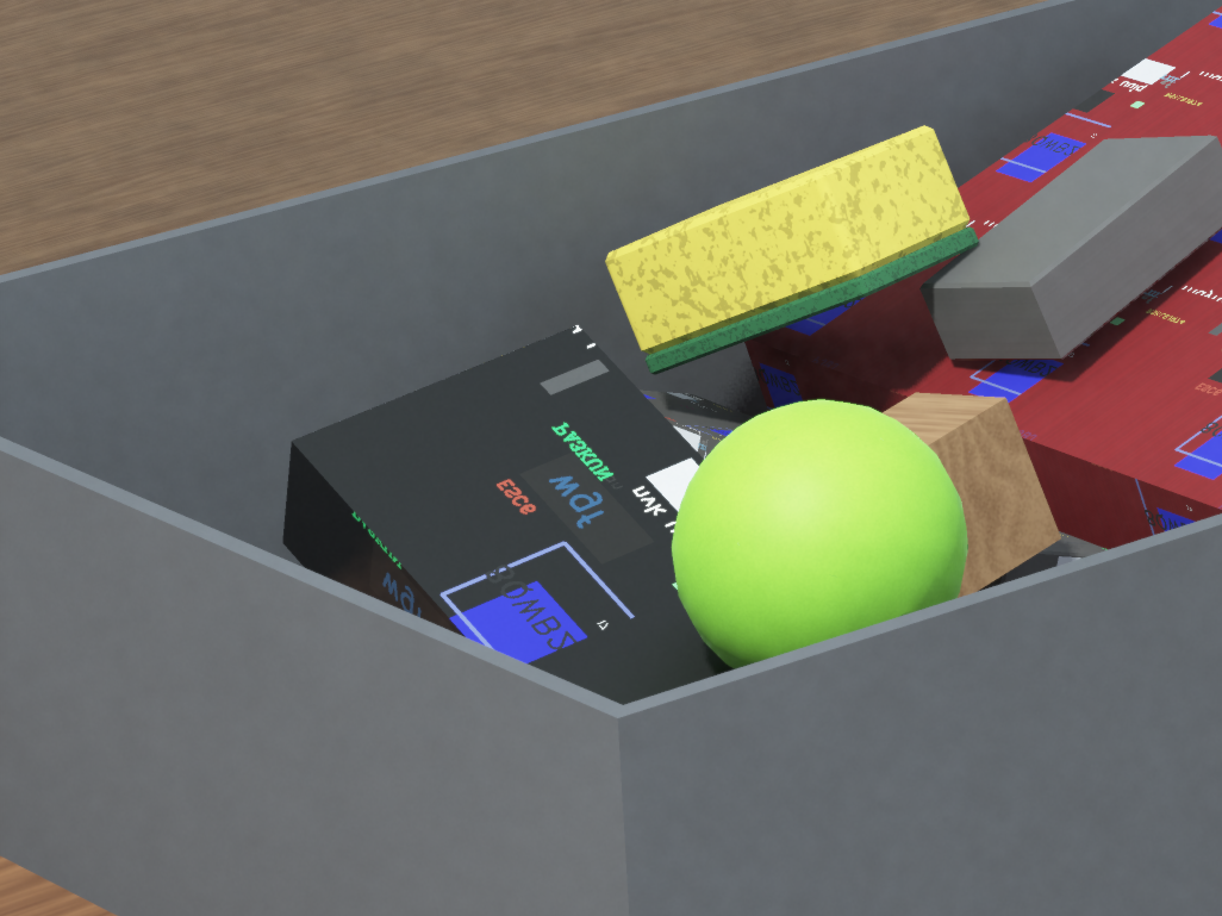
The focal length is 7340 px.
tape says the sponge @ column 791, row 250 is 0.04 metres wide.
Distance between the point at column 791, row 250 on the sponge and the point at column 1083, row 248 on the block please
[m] 0.09 metres
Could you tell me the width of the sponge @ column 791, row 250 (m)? 0.04 metres
